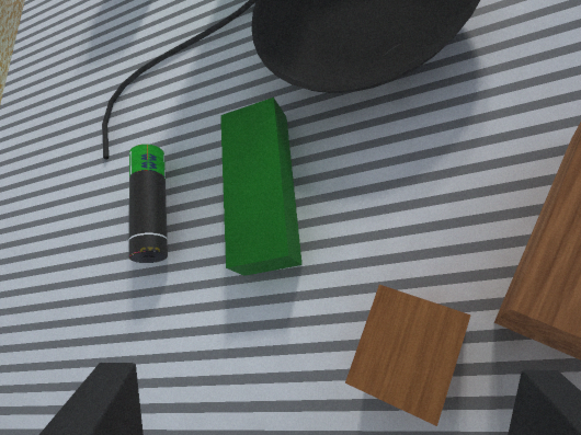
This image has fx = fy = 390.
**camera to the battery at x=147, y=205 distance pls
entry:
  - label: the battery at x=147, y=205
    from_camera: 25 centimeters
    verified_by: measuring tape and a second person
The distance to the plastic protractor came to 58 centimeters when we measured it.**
25 centimeters

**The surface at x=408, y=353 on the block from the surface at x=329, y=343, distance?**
6.2 centimeters

